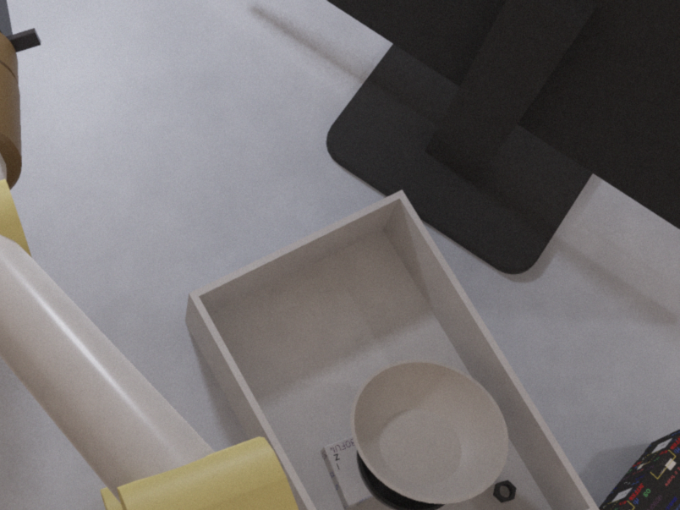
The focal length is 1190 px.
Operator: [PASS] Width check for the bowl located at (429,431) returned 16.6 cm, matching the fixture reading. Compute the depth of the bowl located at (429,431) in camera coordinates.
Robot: Around 128.1 cm.
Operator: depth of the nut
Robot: Around 133.6 cm.
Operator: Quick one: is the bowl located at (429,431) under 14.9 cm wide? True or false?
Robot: False.
